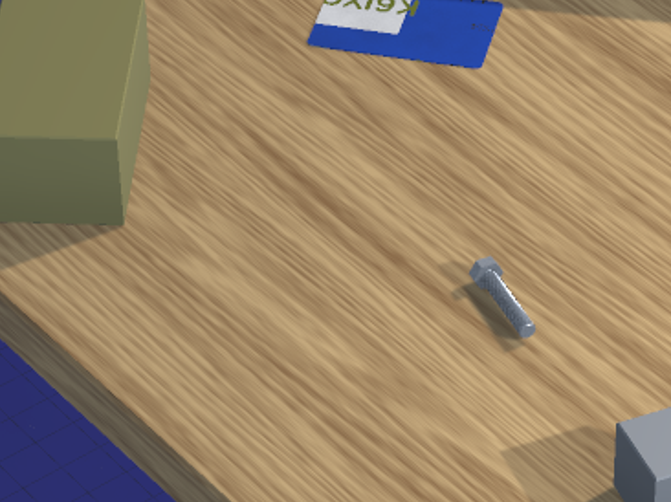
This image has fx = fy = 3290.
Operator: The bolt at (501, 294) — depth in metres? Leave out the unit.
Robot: 1.43
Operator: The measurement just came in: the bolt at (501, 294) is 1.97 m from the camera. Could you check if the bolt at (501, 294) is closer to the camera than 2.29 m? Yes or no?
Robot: Yes
